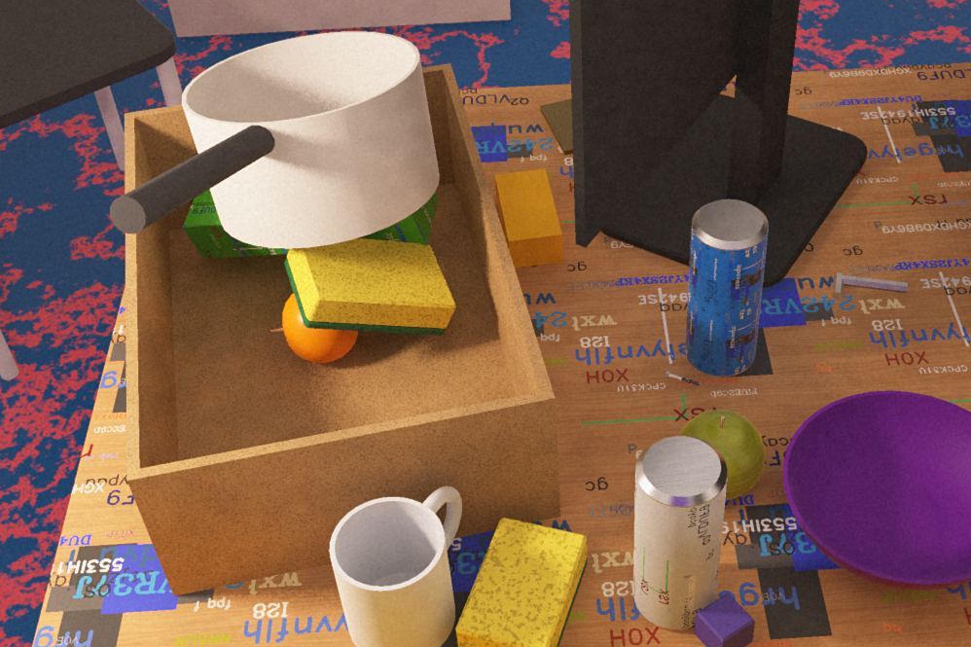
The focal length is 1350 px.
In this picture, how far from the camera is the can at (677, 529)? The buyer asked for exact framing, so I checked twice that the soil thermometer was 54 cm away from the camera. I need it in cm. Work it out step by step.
True size ≈ 5.1 cm
Opposite edges: (635, 532), (721, 534)
Size in the image = √((721 - 635)² + (534 - 532)²) = 86 px
Distance from the camera = focal length · true size / size in the image = 1350 · 5.1 / 86 = 80.1 cm
